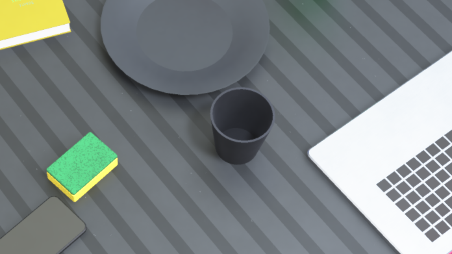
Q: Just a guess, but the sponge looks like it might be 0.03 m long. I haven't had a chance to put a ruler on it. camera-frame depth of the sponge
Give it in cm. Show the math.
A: Actual span ≈ 9.1 cm
Edges: (58, 187), (106, 145)
Span in the image = √((106 - 58)² + (187 - 145)²) = 64 px
Focal length ≈ 960 px
Depth = focal length × actual span / span in the image = 960 × 9.1 / 64 = 136.5 cm
